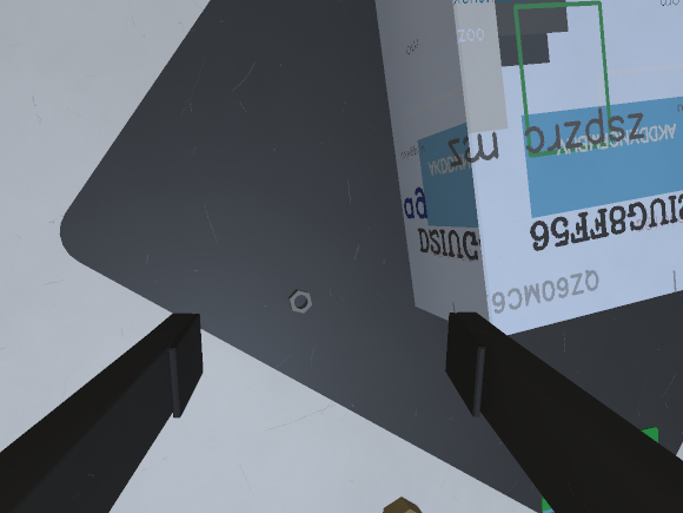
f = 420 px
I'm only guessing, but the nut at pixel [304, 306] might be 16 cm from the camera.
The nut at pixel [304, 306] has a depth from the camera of 20 cm.
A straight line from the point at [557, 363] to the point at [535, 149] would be 14 cm long.
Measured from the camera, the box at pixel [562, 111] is 16 cm away.
